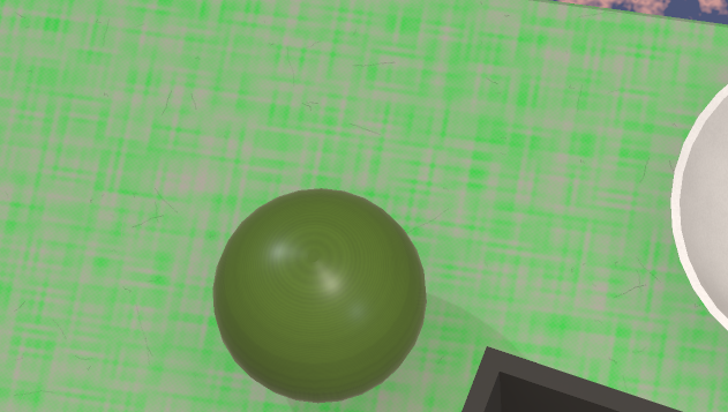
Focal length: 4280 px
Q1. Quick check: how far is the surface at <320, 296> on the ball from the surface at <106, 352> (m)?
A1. 0.11

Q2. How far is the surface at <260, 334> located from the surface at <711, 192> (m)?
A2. 0.17

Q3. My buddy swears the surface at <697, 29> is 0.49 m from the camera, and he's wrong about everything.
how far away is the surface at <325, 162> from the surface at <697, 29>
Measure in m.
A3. 0.14

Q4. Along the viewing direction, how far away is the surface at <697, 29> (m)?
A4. 1.53

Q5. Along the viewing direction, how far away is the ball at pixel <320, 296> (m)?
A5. 1.42

